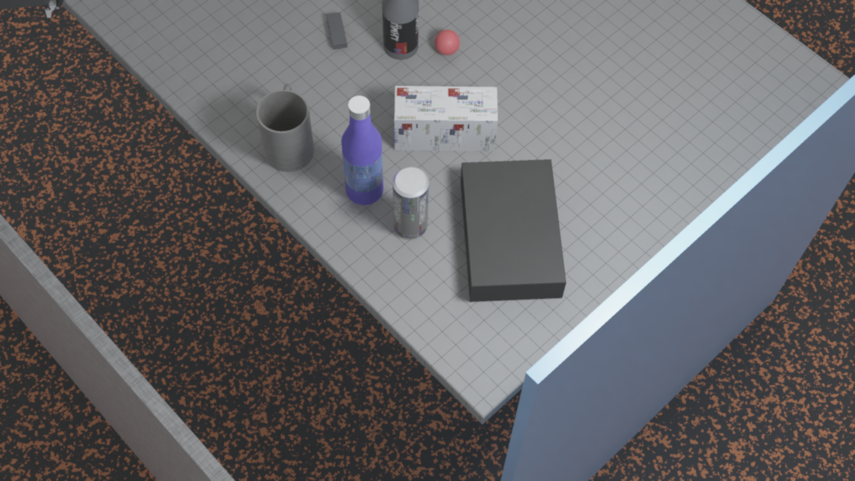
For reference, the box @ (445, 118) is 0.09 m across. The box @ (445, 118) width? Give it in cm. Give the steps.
True size ≈ 9.0 cm (given)
No estimate is needed, so the answer is 9.0 cm.
